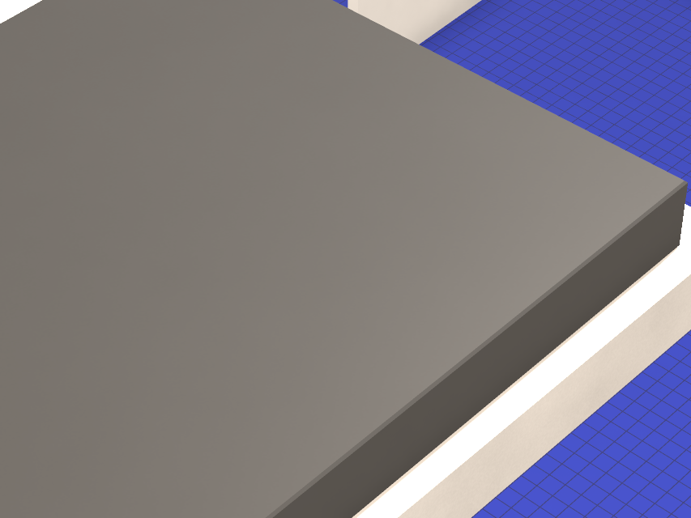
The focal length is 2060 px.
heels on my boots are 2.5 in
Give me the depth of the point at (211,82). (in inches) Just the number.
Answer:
25.2
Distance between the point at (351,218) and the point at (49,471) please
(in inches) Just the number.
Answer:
4.9
